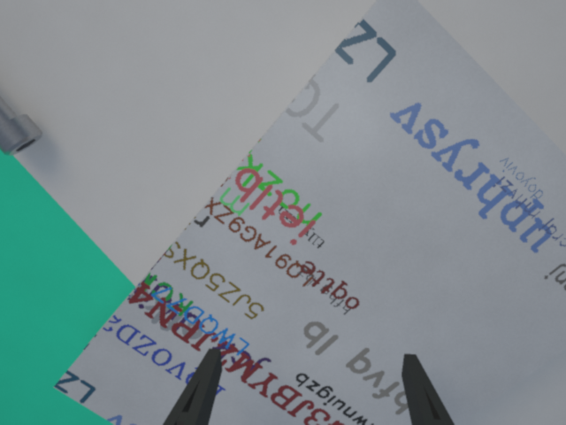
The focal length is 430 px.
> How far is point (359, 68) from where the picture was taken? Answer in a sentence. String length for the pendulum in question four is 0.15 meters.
It's 0.133 meters away.
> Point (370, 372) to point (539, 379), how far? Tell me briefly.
Estimated: 0.09 meters.
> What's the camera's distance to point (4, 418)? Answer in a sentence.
The camera is 0.243 meters from point (4, 418).
